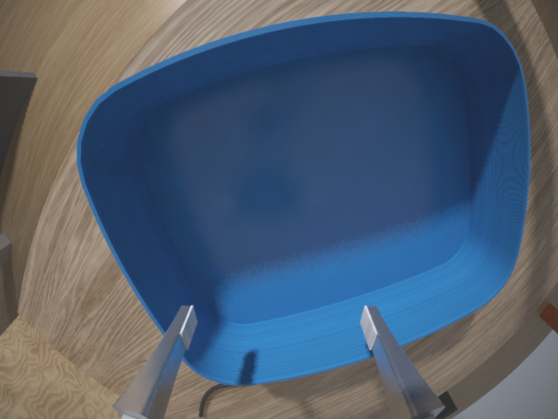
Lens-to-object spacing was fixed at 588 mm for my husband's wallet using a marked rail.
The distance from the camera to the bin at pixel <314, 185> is 172 mm.
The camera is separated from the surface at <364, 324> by 117 mm.
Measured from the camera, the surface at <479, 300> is 148 mm away.
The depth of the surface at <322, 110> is 155 mm.
